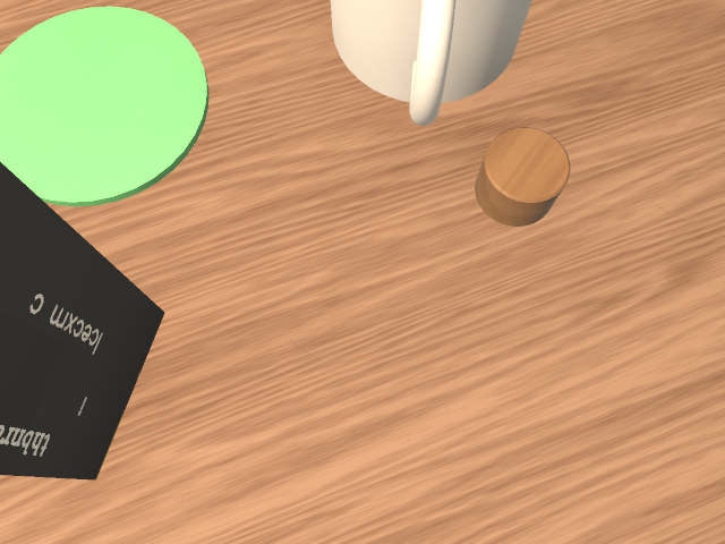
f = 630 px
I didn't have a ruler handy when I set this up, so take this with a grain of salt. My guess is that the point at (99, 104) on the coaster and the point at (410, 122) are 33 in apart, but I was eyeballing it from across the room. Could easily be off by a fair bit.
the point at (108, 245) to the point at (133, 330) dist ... 2 in
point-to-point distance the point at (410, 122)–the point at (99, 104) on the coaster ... 5 in
